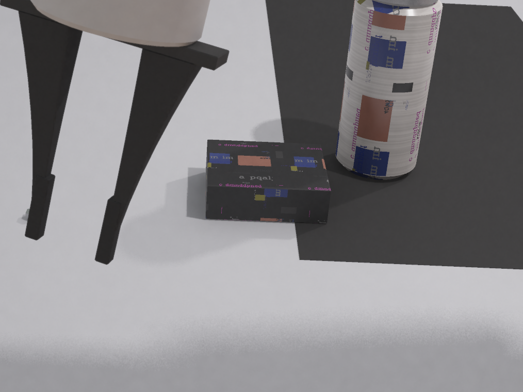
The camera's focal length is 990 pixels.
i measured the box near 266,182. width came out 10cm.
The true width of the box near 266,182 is 10cm.
